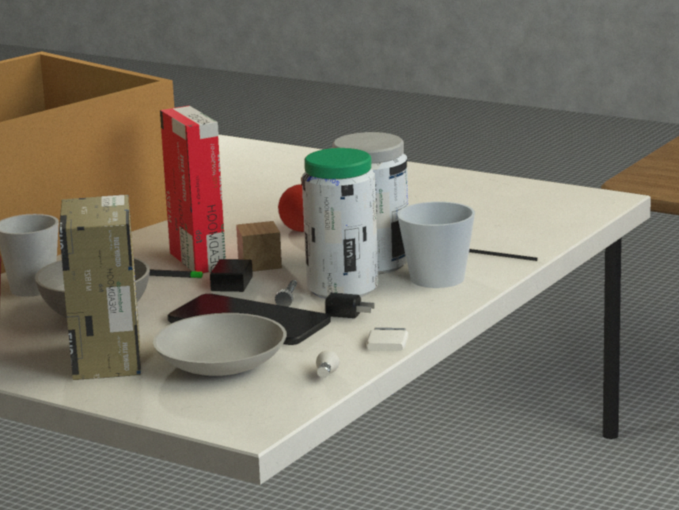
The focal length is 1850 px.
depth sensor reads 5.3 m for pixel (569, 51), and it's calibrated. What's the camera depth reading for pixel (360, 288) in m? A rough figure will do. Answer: 2 m from the camera.
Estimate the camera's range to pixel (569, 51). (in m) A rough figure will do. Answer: 5.3 m from the camera.
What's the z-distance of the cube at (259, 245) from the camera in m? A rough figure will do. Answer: The depth is 2.1 m.
